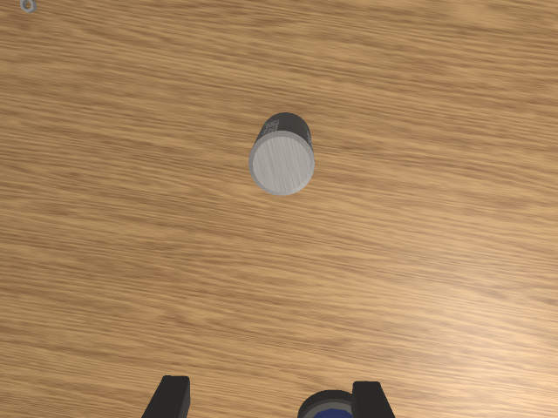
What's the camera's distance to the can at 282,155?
Approximately 38.8 cm.
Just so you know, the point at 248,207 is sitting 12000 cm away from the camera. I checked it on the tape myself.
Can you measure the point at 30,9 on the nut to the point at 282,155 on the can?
Approximately 30.5 cm.
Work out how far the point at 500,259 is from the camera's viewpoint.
Approximately 55 cm.
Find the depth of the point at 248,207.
That 12000 cm doesn't fit this picture. I'd estimate 54.3 cm.
